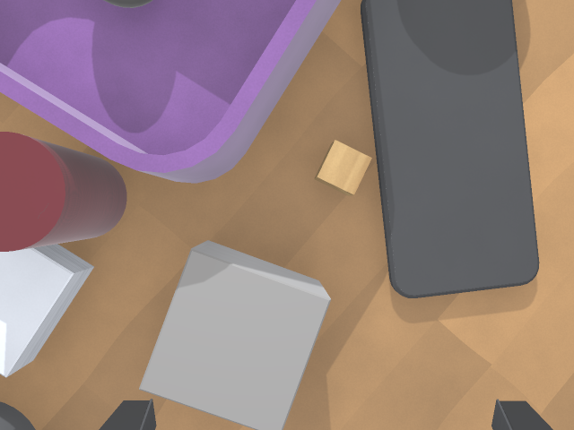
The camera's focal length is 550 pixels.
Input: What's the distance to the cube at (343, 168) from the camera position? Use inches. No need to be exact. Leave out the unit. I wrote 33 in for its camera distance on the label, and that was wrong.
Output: 10
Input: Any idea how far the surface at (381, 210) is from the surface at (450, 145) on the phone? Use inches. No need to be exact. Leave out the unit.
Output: 2
